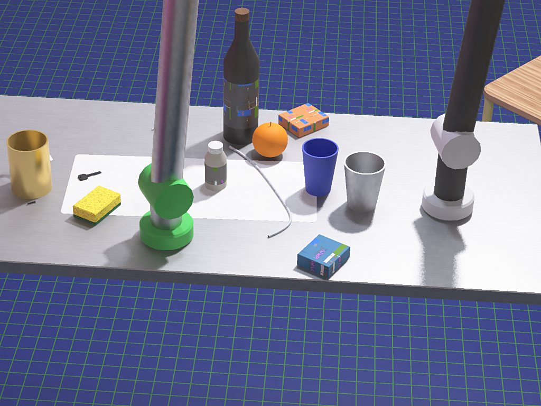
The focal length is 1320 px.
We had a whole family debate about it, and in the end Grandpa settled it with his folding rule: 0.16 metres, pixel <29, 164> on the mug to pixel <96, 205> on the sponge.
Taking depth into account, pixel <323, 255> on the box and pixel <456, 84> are 0.41 metres apart.
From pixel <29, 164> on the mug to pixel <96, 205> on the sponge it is 0.16 metres.
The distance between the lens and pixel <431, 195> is 2.68 metres.
